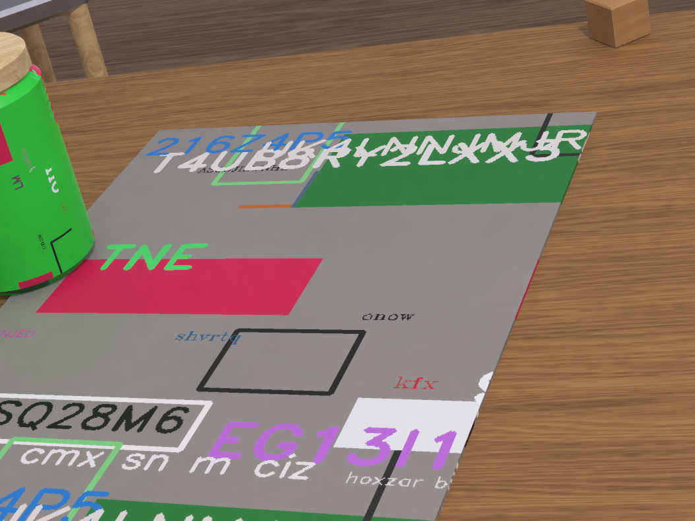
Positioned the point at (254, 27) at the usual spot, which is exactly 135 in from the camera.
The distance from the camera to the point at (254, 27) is 135 in.
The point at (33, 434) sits 32 in from the camera.
